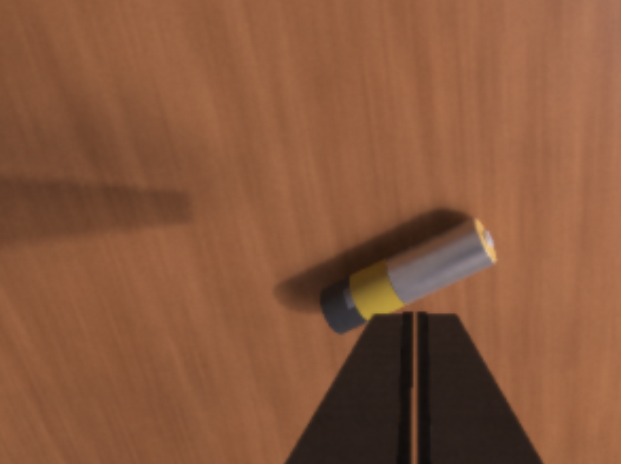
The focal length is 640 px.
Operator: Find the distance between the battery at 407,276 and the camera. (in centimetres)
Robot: About 17.6 cm.
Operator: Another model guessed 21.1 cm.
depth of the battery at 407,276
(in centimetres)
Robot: About 17.6 cm.
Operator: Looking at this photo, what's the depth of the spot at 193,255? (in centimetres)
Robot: About 19.7 cm.
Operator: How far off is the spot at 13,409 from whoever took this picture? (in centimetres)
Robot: About 24 cm.
